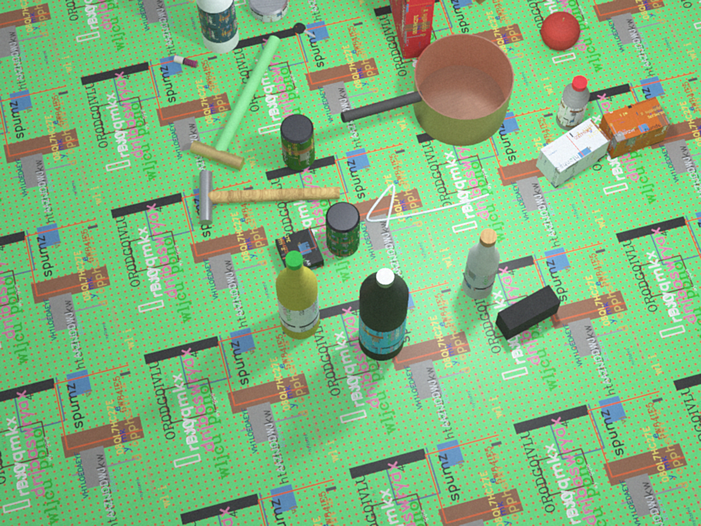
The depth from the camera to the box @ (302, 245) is 264 centimetres.
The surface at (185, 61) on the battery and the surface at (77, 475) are 90 centimetres apart.
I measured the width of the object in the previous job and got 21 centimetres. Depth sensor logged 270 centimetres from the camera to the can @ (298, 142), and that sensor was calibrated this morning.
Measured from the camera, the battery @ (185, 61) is 290 centimetres away.
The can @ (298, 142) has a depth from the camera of 270 centimetres.
